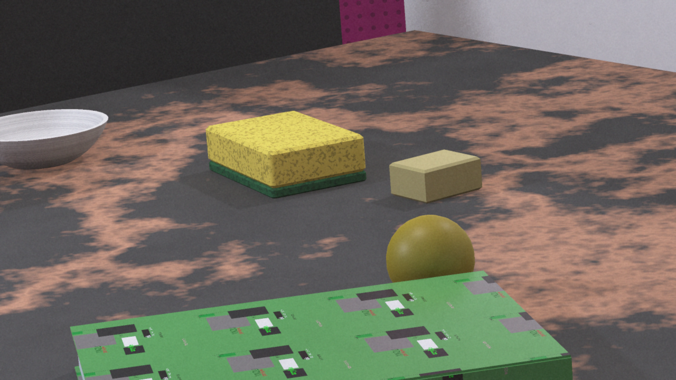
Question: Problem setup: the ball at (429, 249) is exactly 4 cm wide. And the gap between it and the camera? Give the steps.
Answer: True size = 4.0 cm, as given
Edges: (386, 252), (471, 240)
Size in pixels = sqrt((471 - 386)^2 + (252 - 240)^2) = 86 px
Focal length: about 2100 px
Distance from the camera = focal length * true size / size in pixels = 2100 * 4.0 / 86 = 97.7 cm
